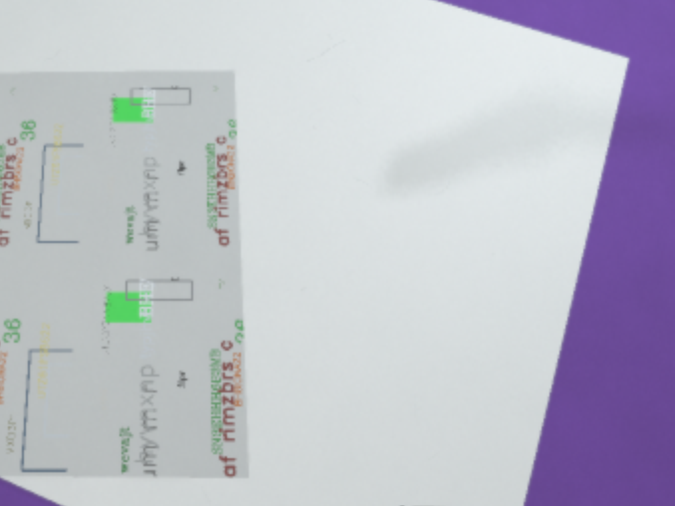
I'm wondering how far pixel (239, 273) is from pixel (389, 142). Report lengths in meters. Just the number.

0.106

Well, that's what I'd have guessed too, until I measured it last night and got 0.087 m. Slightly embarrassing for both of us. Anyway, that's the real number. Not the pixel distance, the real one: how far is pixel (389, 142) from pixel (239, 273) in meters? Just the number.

0.087

